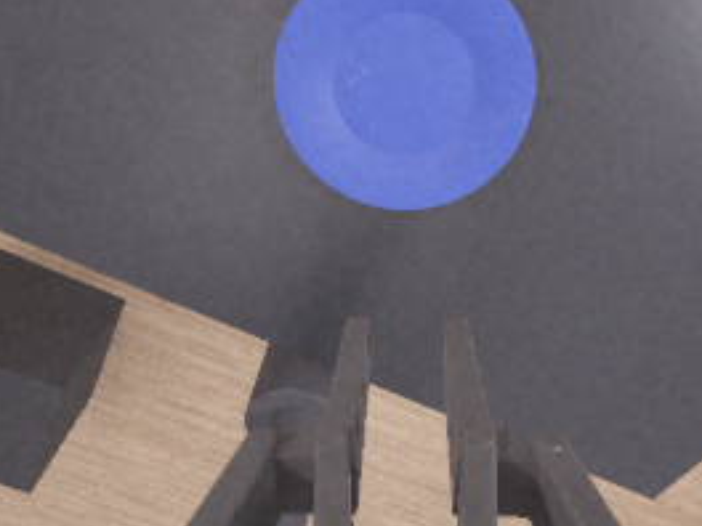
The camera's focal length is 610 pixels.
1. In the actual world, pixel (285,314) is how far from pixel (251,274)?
Taking depth into account, pixel (285,314) and pixel (251,274) are 4.5 centimeters apart.
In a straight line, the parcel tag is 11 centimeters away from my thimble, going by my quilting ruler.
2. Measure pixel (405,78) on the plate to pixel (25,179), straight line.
A string stretched from pixel (405,78) on the plate to pixel (25,179) would measure 28.4 centimeters.
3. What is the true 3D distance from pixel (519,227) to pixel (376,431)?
The vector from pixel (519,227) to pixel (376,431) has a length of 146.7 centimeters.
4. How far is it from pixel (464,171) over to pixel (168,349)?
Taking depth into account, pixel (464,171) and pixel (168,349) are 144.9 centimeters apart.
